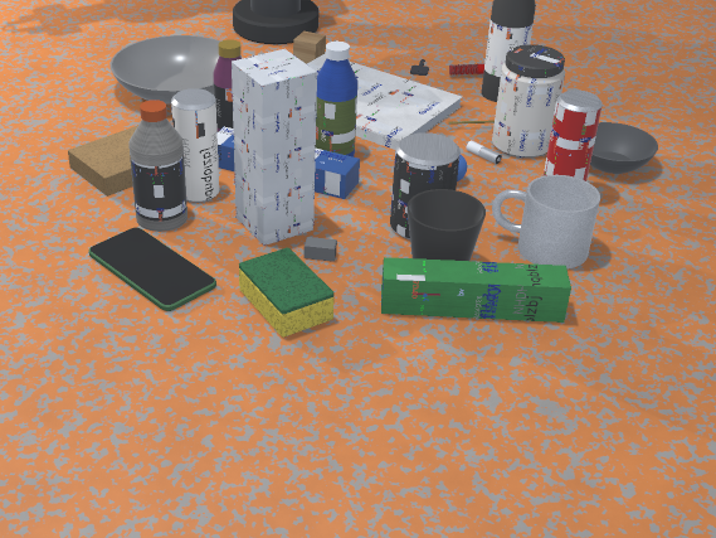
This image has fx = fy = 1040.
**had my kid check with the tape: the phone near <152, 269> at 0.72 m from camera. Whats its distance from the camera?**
Measured from the camera, the phone near <152, 269> is 0.72 m away.

